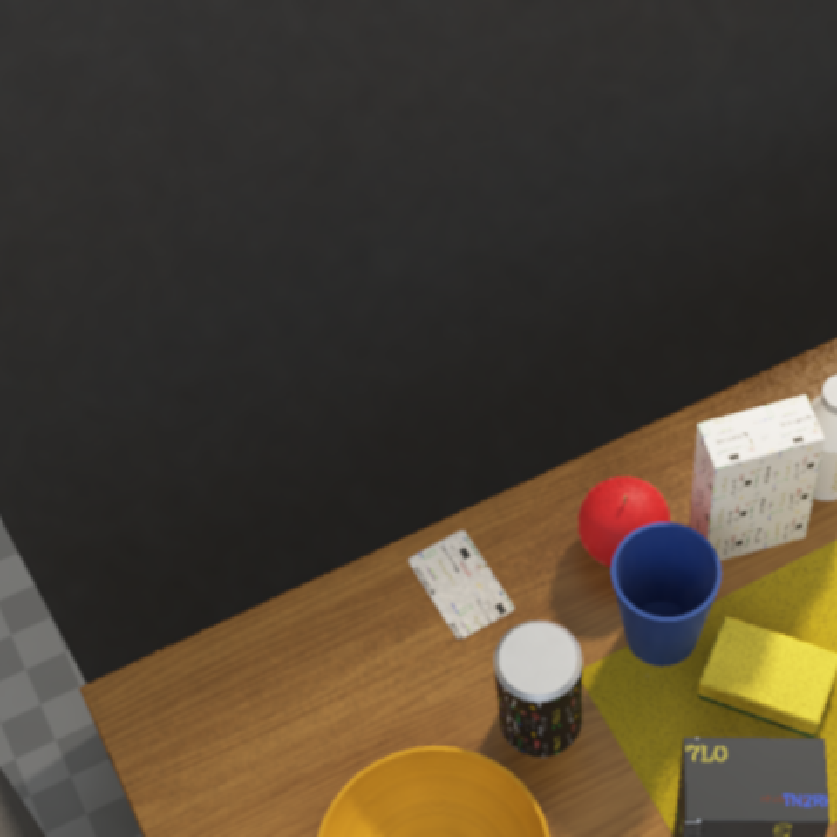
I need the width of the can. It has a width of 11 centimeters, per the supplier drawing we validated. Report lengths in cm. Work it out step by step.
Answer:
Physical size: about 11.0 cm (given)
So the width is 11.0 cm.
